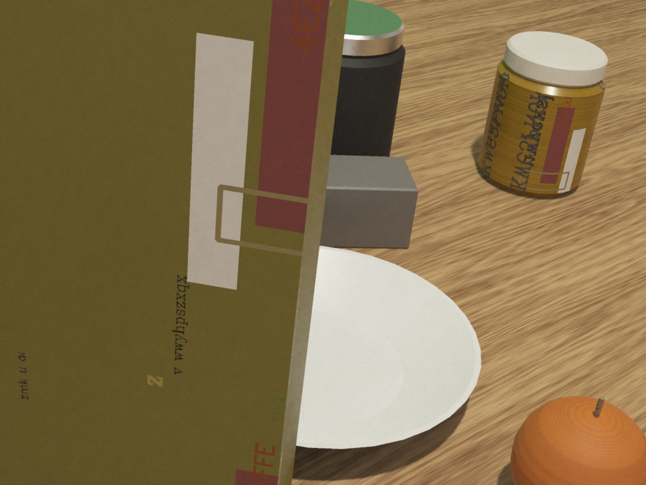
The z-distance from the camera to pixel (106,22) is 277 mm.
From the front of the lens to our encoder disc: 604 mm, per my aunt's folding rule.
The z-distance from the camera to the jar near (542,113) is 682 mm.
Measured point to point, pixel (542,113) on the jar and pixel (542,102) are 8 mm apart.
